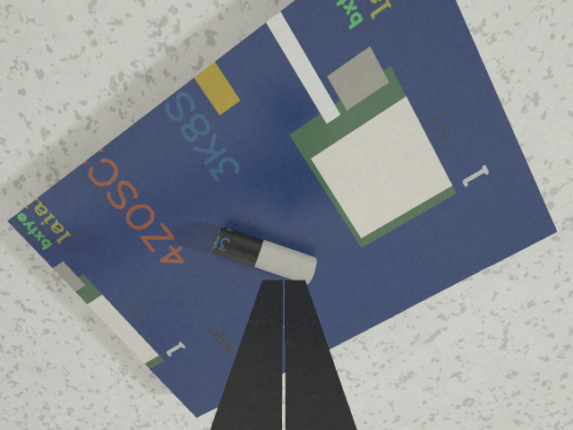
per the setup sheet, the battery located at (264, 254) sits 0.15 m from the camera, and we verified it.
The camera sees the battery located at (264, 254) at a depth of 0.15 m.
